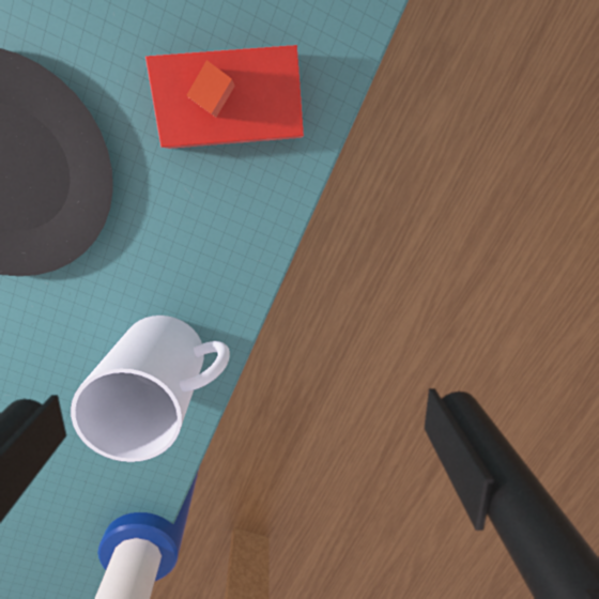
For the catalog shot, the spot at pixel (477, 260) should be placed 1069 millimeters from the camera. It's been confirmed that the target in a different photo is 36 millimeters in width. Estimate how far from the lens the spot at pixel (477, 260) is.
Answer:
That's 1327 millimeters.
